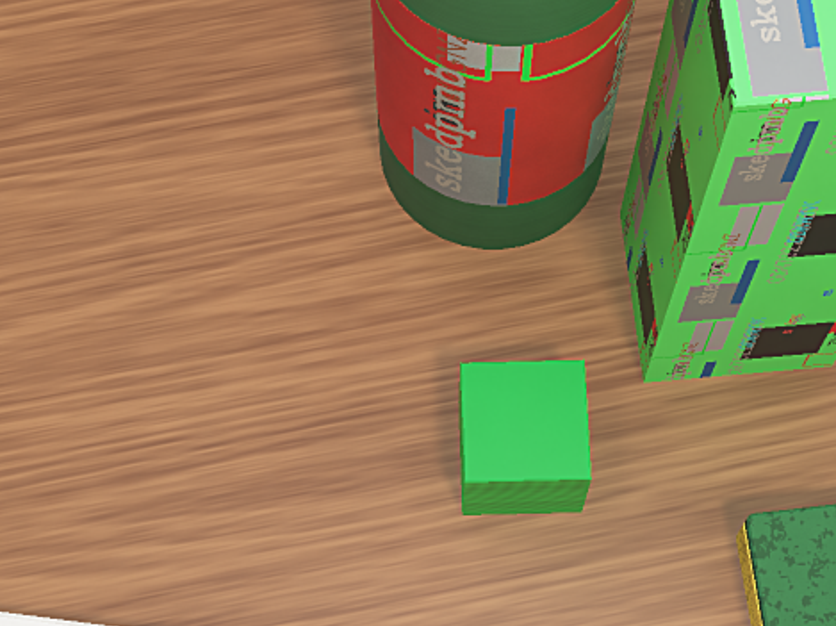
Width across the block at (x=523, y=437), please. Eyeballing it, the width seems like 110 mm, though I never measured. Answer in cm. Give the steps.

Depth ≈ 63.9 cm
Edge pixels: (461, 439), (587, 435)
Apparent size = √((587 − 461)² + (439 − 435)²) = 126 px
Focal length ≈ 1850 px
True size = depth × apparent size / focal length = 63.9 × 126 / 1850 = 4.4 cm
